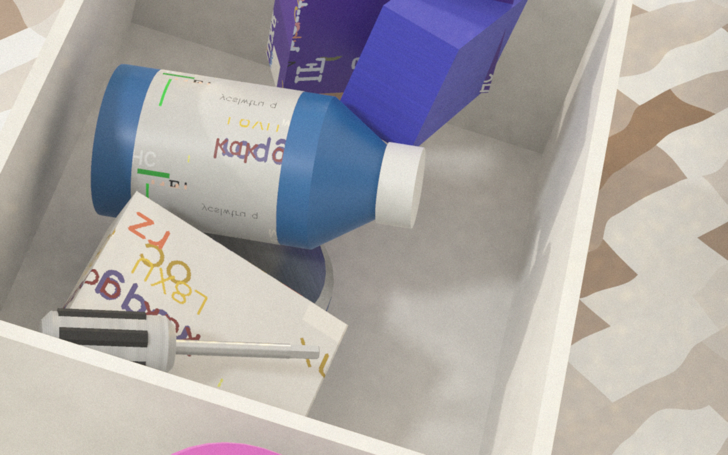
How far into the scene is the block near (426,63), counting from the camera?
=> 812 millimetres
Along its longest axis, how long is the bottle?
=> 119 millimetres
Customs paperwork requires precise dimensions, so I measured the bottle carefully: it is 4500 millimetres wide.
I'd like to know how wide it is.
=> 4500 millimetres can't be right. It looks like about 56 millimetres.
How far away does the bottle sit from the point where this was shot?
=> 792 millimetres
